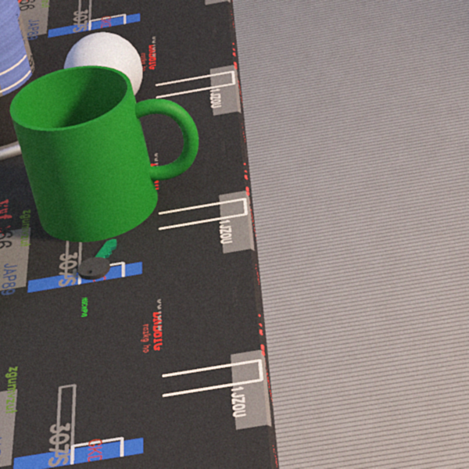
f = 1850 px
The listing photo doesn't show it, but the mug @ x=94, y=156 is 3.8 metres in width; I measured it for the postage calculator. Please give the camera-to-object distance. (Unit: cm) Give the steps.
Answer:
3.8 metres can't be right, so I'll go by the picture.
Real size ≈ 11.5 cm
Opposite edges: (27, 170), (194, 123)
Apparent size = √((194 - 27)² + (170 - 123)²) = 173 px
Depth = focal length · real size / apparent size = 1850 · 11.5 / 173 = 123.0 cm
